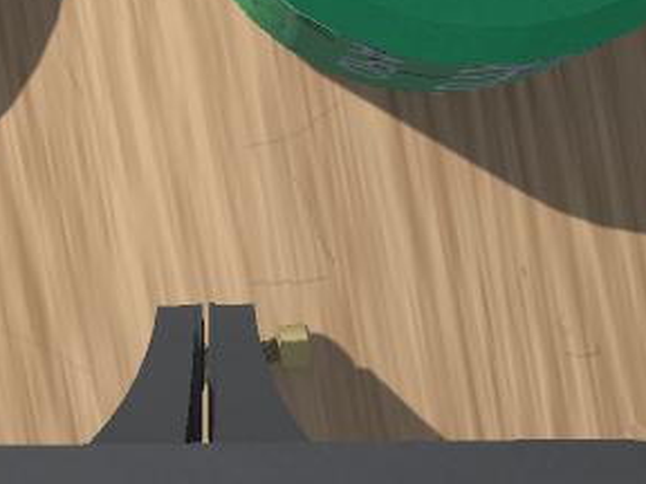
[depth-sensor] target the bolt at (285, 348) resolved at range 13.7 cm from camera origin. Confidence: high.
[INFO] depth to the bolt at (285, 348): 13.7 cm.
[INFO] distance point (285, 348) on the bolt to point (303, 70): 4.7 cm.
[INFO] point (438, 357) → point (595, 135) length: 4.5 cm.
